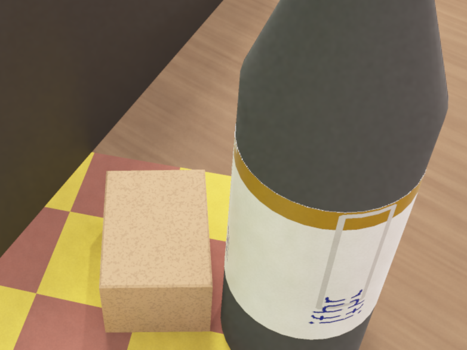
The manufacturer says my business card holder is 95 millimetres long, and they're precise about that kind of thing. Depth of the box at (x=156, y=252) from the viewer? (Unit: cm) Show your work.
Actual size ≈ 6.9 cm
Edges: (154, 170), (156, 332)
Size in pixels = √((156 - 154)² + (332 - 170)²) = 162 px
Focal length ≈ 710 px
Depth = focal length × actual size / size in pixels = 710 × 6.9 / 162 = 30.2 cm
